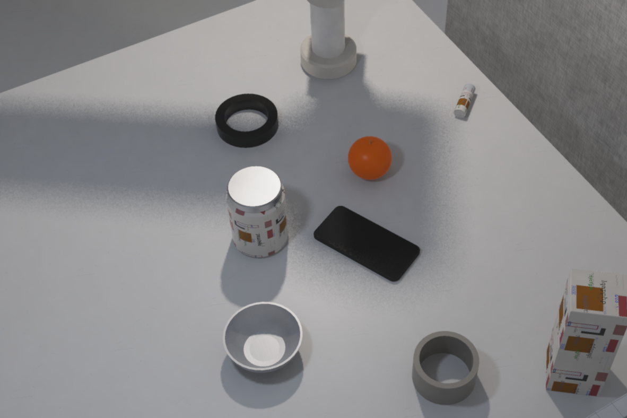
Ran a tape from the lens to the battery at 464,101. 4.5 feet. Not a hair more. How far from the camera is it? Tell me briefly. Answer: The battery at 464,101 has a depth from the camera of 4.5 feet.
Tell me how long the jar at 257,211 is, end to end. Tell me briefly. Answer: The longest visible dimension of the jar at 257,211 is 0.4 feet.
